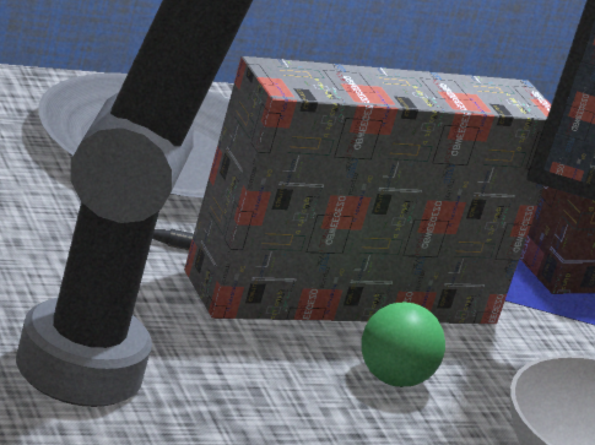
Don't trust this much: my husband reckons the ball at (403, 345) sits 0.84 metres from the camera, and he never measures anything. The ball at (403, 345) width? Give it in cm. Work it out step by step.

Distance from the camera ≈ 143.4 cm
Edges: (361, 345), (444, 345)
Apparent span = 444 − 361 = 83 px
Focal length ≈ 2160 px
Physical span = distance from the camera × apparent span / focal length = 143.4 × 83 / 2160 = 5.5 cm
